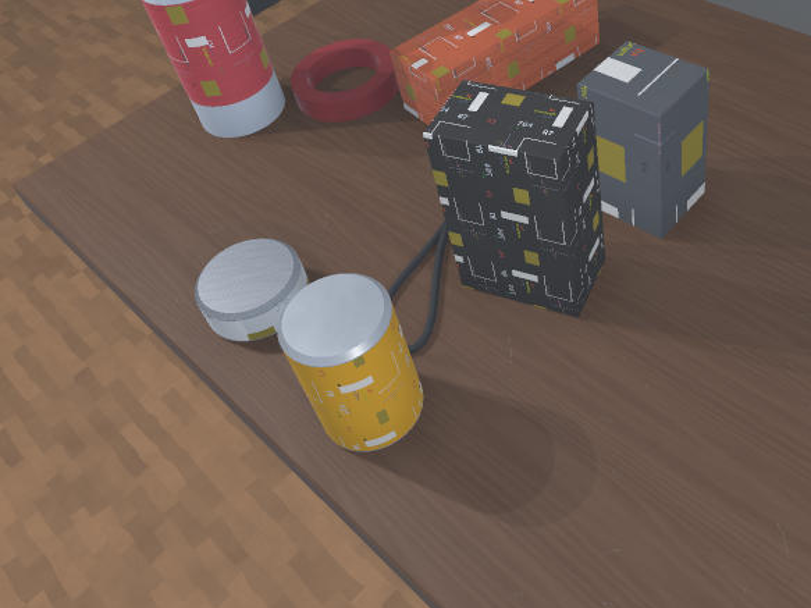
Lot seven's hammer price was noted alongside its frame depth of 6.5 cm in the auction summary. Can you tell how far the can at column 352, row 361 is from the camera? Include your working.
True size ≈ 7.0 cm
Endpoints: (303, 387), (404, 337)
Apparent size = √((404 - 303)² + (387 - 337)²) = 113 px
Focal length ≈ 860 px
Depth = focal length · true size / apparent size = 860 · 7.0 / 113 = 53.3 cm
